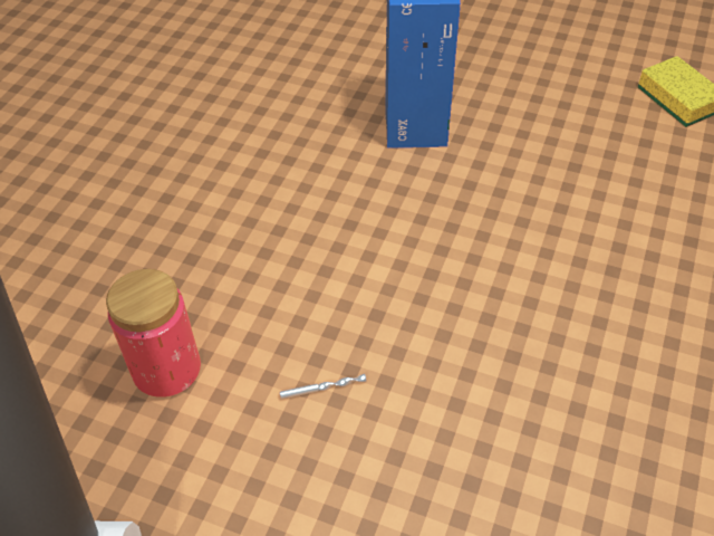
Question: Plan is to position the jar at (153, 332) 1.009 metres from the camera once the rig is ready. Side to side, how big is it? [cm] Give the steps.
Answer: Distance ≈ 77.5 cm
Edges: (119, 344), (189, 321)
Size in the image = √((189 − 119)² + (344 − 321)²) = 74 px
Focal length ≈ 850 px
True size = distance × size in the image / focal length = 77.5 × 74 / 850 = 6.7 cm
